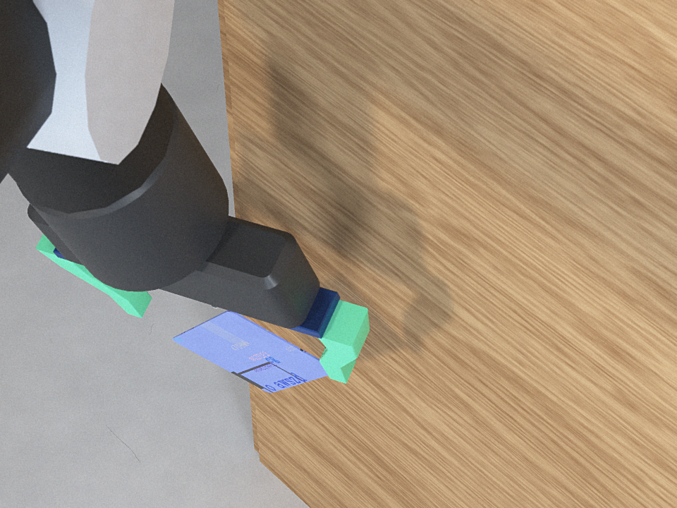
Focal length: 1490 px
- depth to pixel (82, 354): 94.9 cm
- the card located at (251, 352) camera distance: 65.7 cm
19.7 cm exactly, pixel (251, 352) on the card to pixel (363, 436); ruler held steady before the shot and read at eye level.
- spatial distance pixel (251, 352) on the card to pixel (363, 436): 19.7 cm
